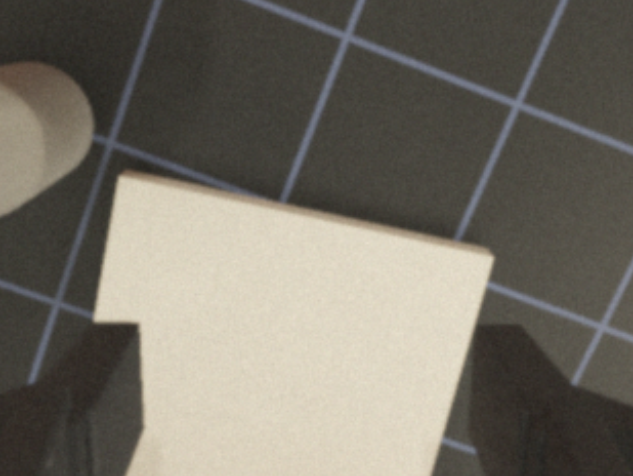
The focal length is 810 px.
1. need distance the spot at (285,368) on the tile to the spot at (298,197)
4.4 centimetres
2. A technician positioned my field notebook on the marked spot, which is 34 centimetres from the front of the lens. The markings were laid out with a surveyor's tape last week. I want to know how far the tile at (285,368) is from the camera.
20.8 centimetres
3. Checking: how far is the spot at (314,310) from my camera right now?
20.3 centimetres
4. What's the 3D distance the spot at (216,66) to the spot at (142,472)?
10.8 centimetres
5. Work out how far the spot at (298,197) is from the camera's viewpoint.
20.3 centimetres
